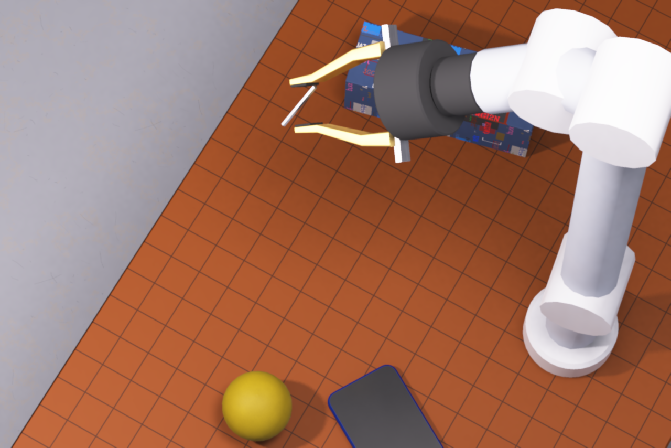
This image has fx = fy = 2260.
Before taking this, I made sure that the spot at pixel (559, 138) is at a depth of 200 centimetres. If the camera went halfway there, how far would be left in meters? It works out to 1 m.
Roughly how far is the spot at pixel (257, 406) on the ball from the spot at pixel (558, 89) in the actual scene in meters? 0.46 m
